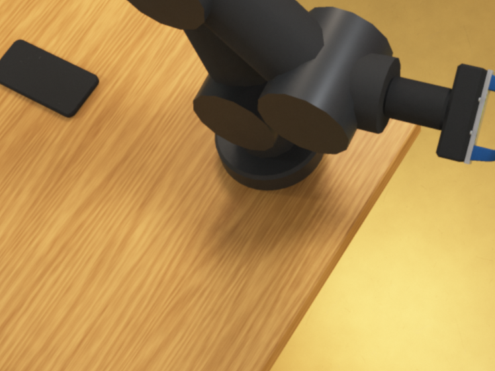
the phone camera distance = 1.56 metres
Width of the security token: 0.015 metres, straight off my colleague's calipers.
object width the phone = 0.07 metres
